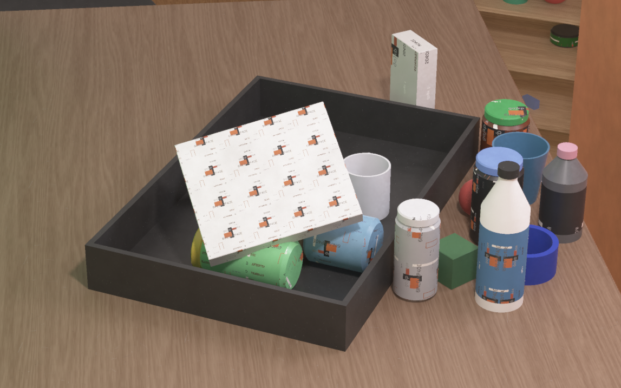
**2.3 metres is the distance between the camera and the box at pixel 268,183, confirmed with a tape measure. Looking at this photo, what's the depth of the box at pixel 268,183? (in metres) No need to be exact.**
2.3 metres

